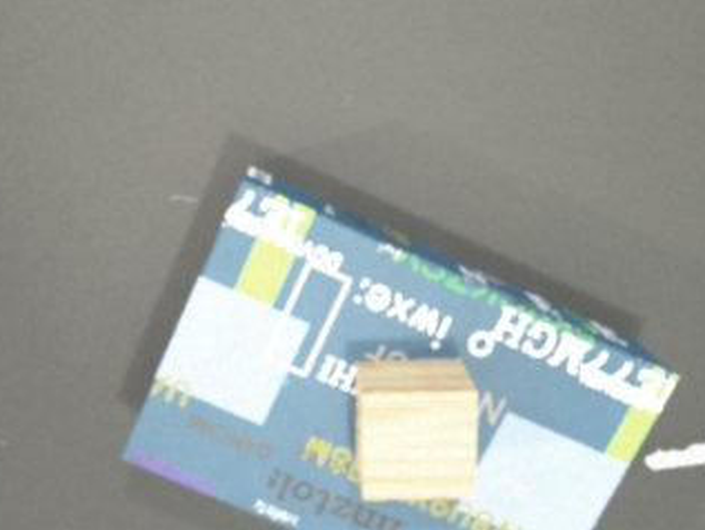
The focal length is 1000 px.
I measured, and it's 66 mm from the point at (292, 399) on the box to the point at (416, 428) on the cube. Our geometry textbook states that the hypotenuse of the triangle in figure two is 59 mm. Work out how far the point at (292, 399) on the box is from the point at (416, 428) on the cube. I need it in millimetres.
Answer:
66 mm
